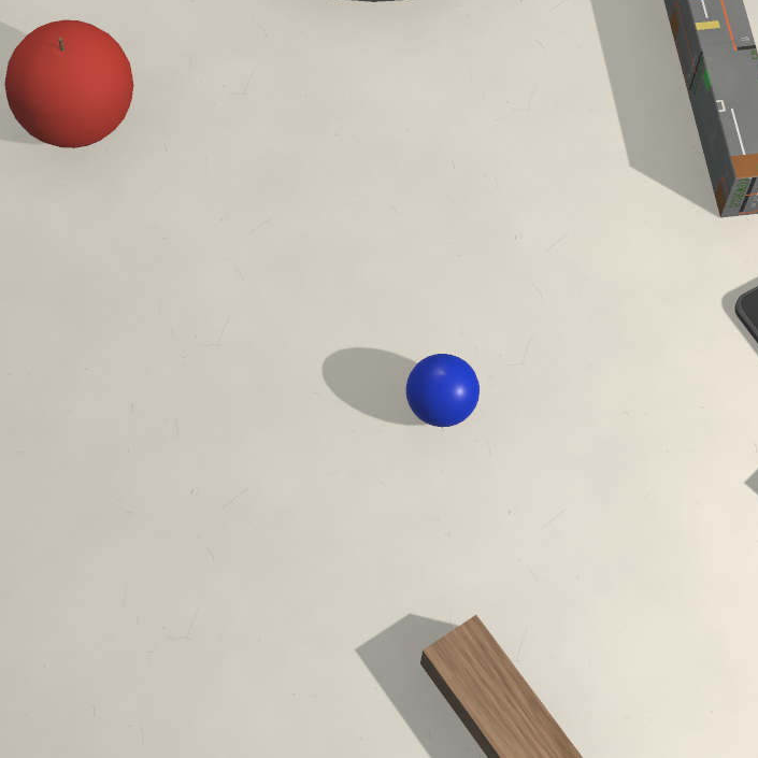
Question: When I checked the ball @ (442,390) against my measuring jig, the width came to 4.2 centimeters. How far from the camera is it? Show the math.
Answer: Actual size = 4.2 cm (your figure)
Edge pixels: (405, 390), (478, 390)
Apparent size = 478 - 405 = 73 px
Focal length ≈ 1840 px
Depth = focal length * actual size / apparent size = 1840 * 4.2 / 73 = 105.9 cm
